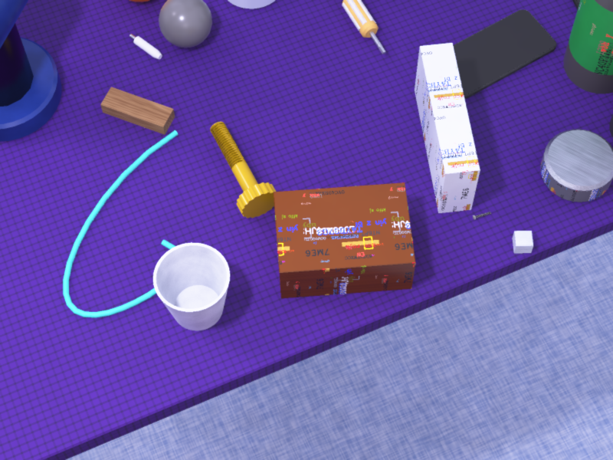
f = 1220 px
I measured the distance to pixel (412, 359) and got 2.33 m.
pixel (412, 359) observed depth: 2.33 m
